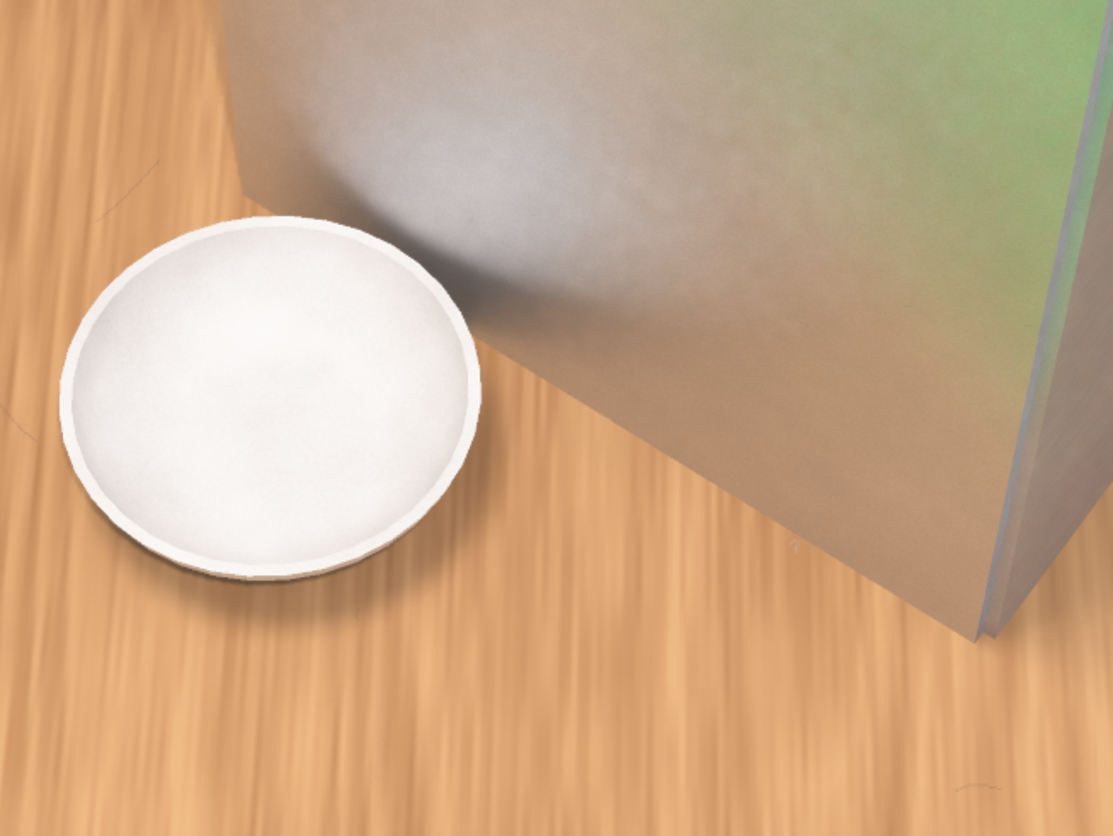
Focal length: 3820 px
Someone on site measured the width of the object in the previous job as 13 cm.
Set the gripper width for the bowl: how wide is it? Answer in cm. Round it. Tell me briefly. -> Width-wise, the bowl comes in at 10 cm.
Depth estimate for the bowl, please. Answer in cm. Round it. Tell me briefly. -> The bowl sits 97 cm from the camera.
